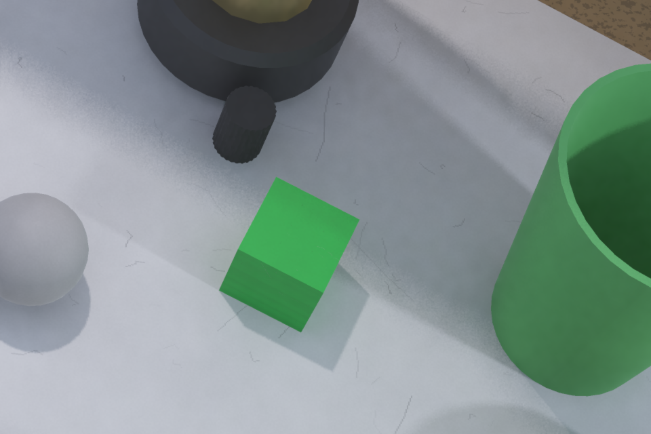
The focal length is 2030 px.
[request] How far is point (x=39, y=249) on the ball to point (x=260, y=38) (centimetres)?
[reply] 12.6 cm
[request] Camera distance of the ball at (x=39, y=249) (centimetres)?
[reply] 69.3 cm
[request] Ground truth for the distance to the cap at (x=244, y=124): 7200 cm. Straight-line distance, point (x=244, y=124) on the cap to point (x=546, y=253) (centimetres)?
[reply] 12.9 cm
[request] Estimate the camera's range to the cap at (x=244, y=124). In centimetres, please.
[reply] Roughly 75.1 cm. The 7200 cm figure must have the wrong number or unit.
